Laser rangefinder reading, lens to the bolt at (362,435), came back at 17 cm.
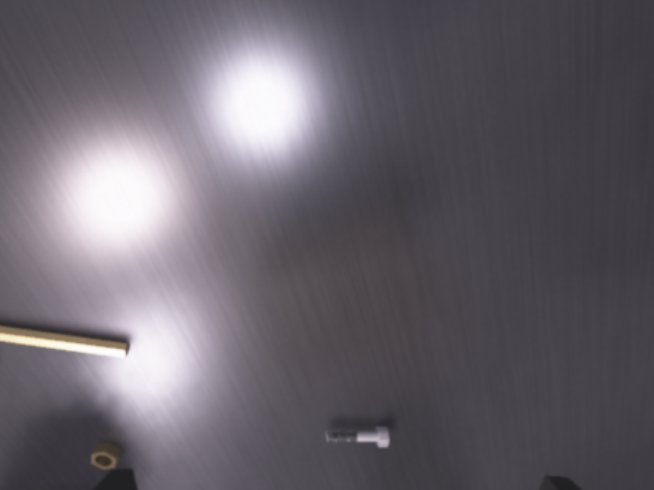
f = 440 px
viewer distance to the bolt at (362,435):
17 cm
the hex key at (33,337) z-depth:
14 cm
